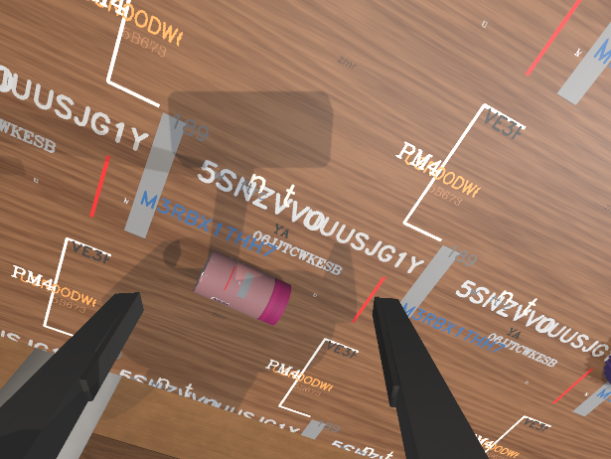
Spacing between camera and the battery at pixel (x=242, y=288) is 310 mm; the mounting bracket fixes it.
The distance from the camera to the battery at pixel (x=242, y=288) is 310 mm.
